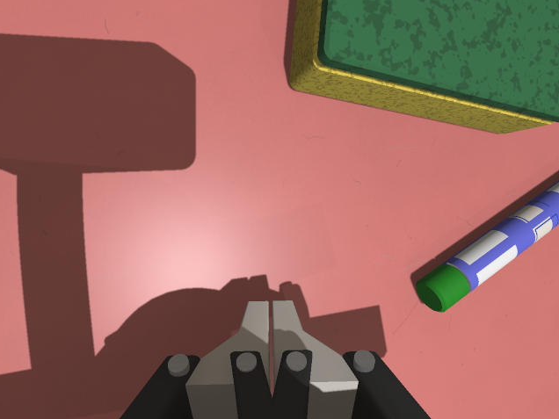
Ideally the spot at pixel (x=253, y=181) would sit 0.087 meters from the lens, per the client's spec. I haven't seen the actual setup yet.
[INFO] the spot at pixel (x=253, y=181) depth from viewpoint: 0.115 meters
